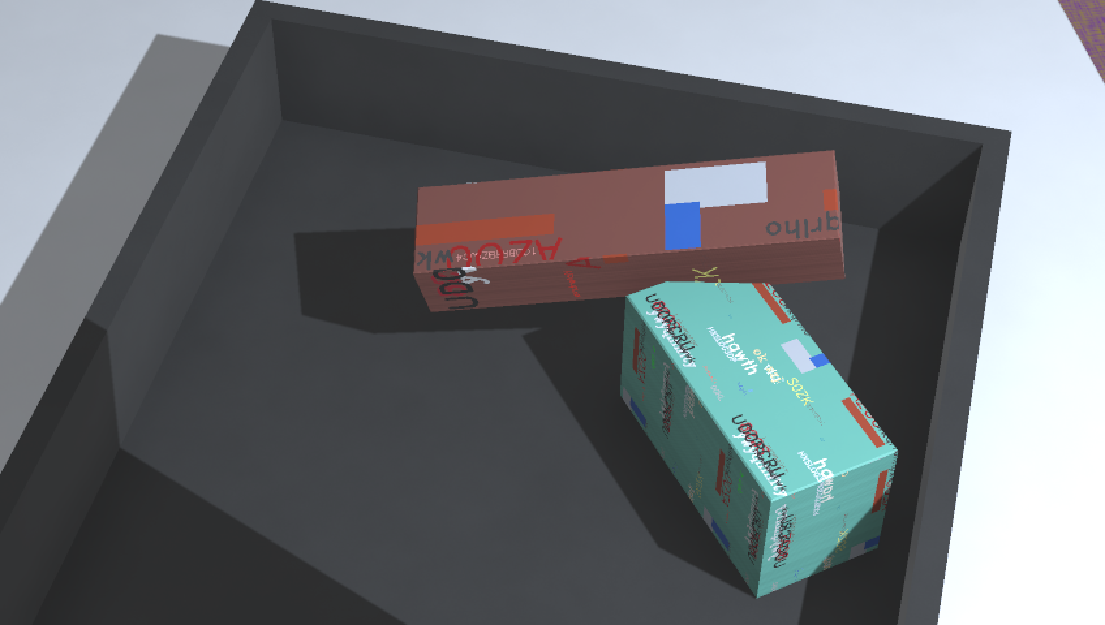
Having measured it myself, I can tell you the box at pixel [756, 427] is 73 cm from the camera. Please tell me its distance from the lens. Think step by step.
Distance = 73.0 cm, as given
Answer: 73.0 cm
